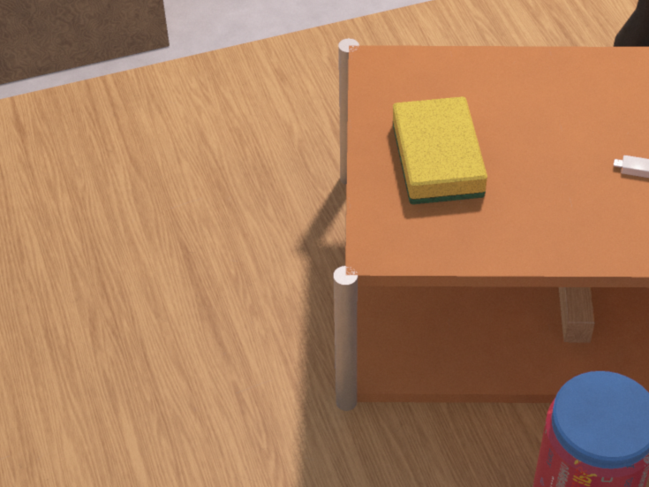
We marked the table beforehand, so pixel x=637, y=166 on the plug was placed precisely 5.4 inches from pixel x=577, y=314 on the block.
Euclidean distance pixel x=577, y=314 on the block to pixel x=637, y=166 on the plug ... 5.4 inches
